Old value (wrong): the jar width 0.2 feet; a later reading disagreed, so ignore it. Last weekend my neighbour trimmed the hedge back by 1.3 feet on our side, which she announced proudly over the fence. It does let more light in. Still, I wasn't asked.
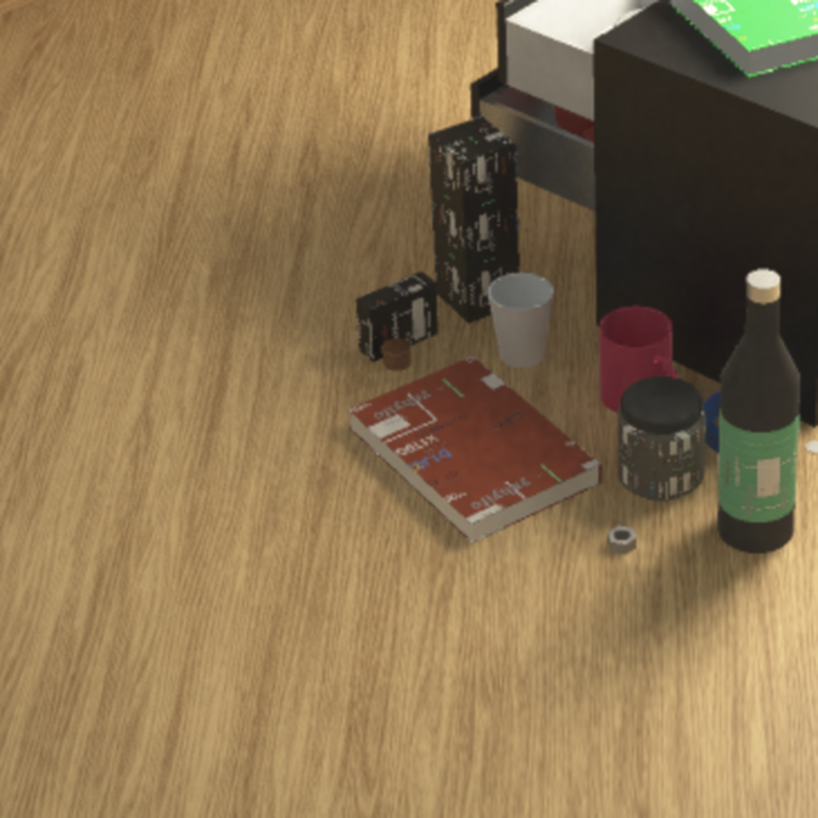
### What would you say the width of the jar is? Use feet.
My estimate is 0.3 feet.

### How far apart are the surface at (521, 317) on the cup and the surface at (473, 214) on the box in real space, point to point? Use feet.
Close to 0.4 feet.

